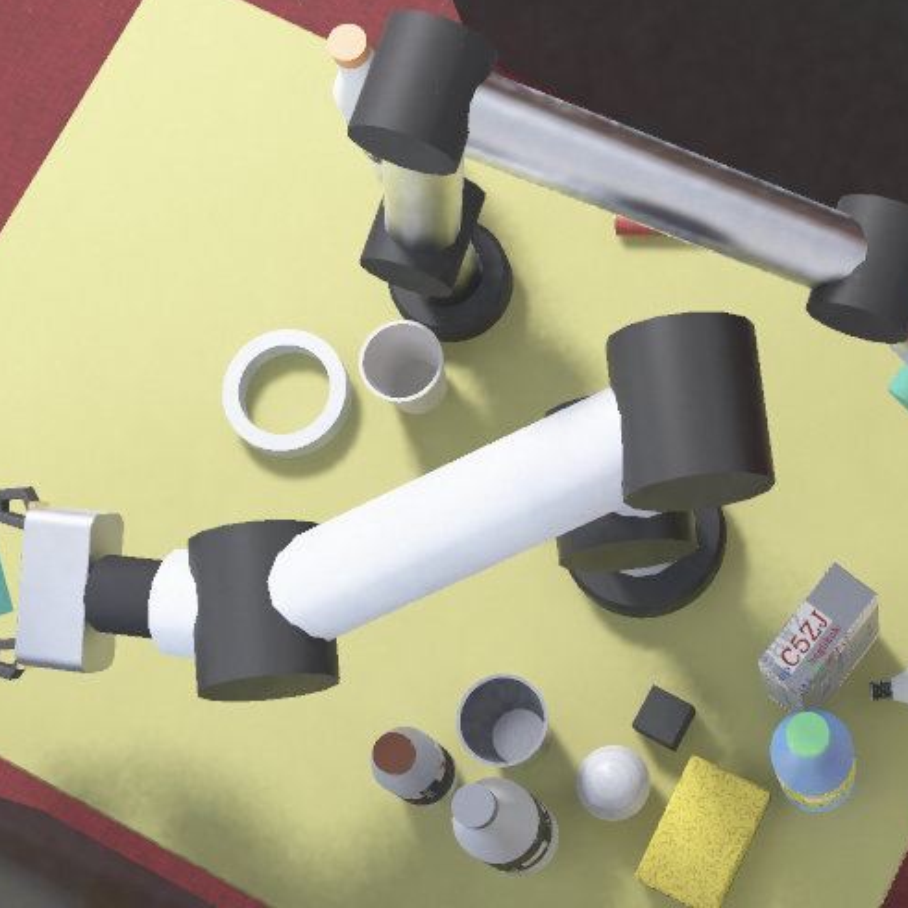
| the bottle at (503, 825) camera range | 1.8 m |
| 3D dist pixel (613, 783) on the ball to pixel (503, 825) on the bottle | 0.14 m |
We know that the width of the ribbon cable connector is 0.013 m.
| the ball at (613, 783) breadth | 0.05 m |
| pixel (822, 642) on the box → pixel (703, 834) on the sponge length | 0.21 m |
